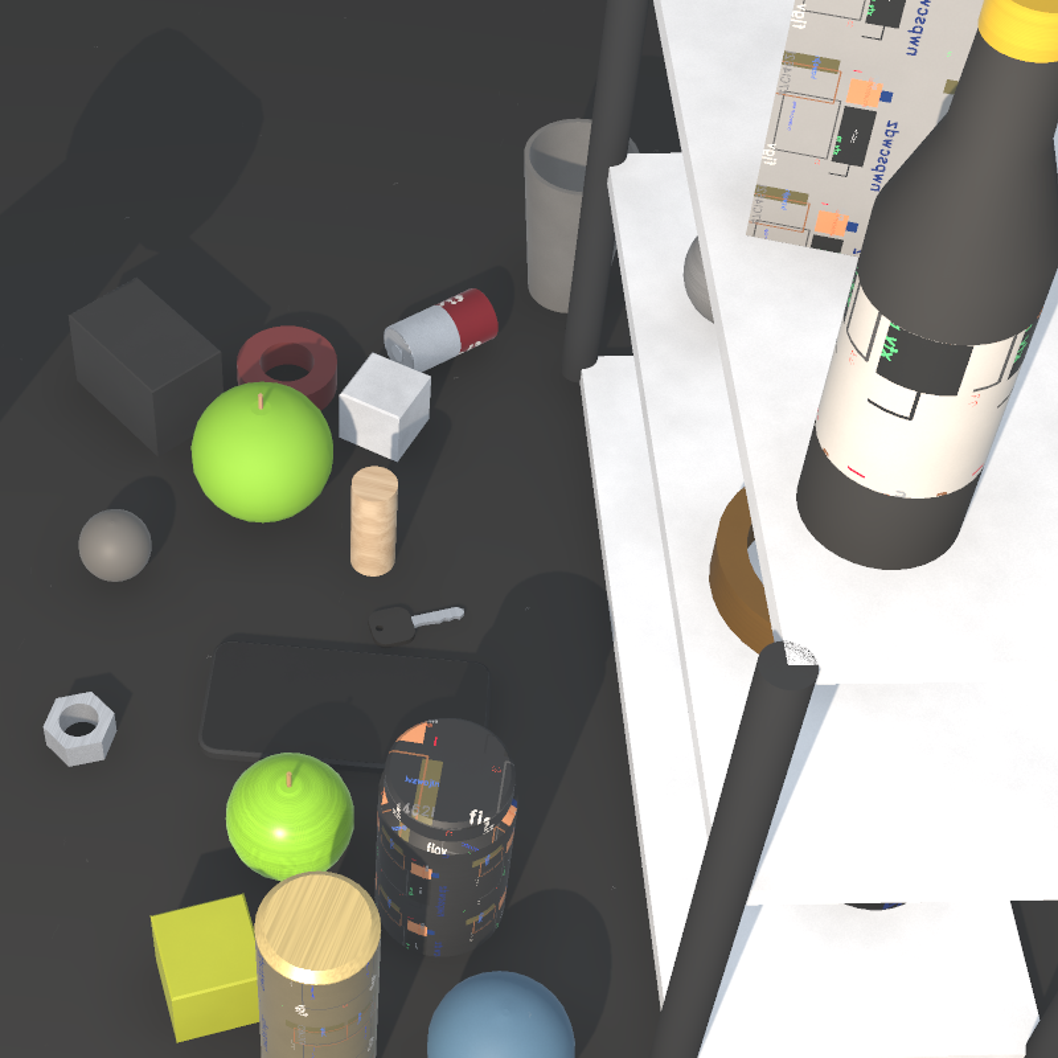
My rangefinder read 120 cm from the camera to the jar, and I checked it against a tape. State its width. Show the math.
Distance = 120.0 cm, as given
Opposite edges: (377, 834), (512, 840)
Size in pixels = sqrt((512 - 377)^2 + (840 - 834)^2) = 135 px
Focal length: about 2100 px
Real size = distance * size in pixels / focal length = 120.0 * 135 / 2100 = 7.7 cm
